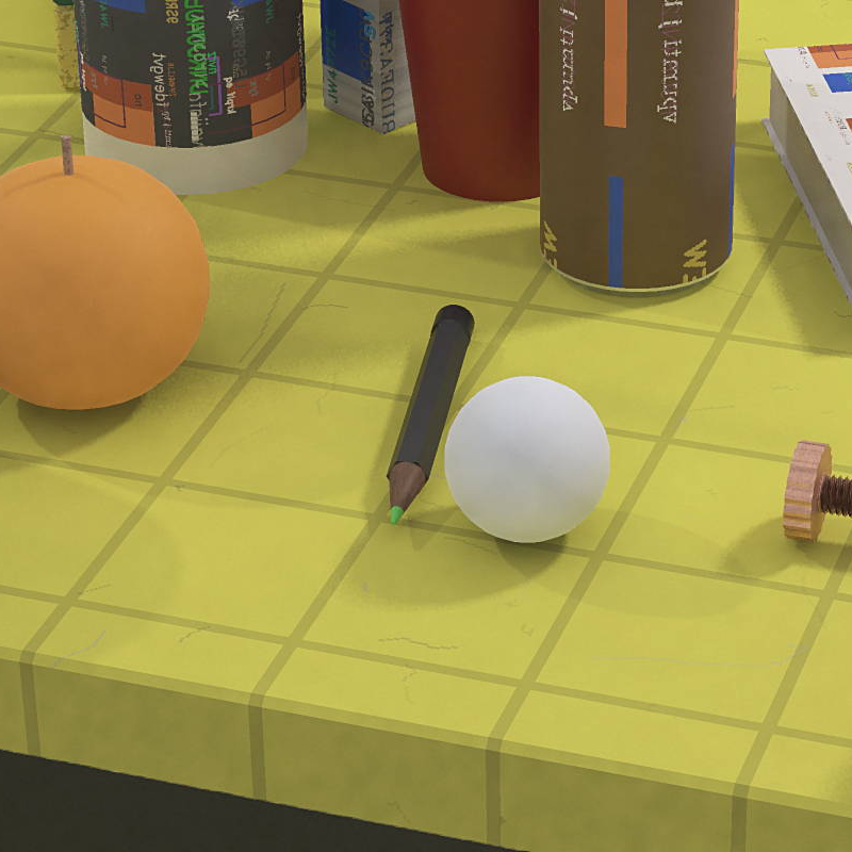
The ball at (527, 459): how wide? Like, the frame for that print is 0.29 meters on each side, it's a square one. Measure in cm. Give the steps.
Depth ≈ 83.2 cm
Edge pixels: (468, 401), (585, 517)
Size in pixels = √((585 − 468)² + (517 − 401)²) = 165 px
Focal length ≈ 3510 px
True size = depth × size in pixels / focal length = 83.2 × 165 / 3510 = 3.9 cm
